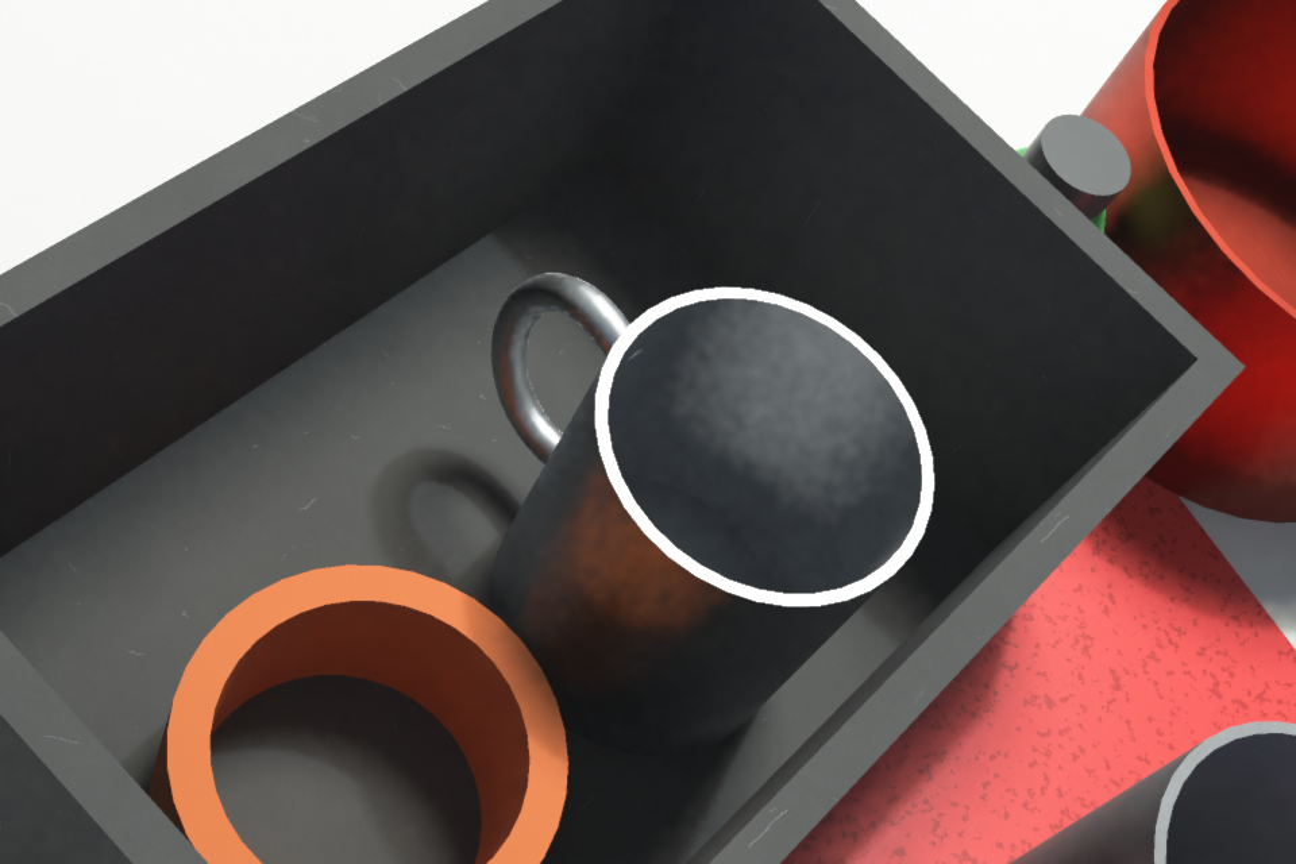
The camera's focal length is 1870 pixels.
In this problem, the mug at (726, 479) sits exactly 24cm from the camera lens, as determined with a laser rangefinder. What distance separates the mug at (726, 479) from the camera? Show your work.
Depth = 24.0 cm (as stated)
Answer: 24.0 cm
